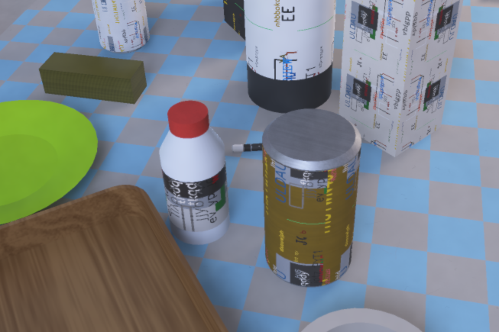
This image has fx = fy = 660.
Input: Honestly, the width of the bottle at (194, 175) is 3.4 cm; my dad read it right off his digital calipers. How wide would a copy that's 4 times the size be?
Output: 13.6 cm
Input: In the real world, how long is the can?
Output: about 9.4 cm
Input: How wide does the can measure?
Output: about 4.5 cm
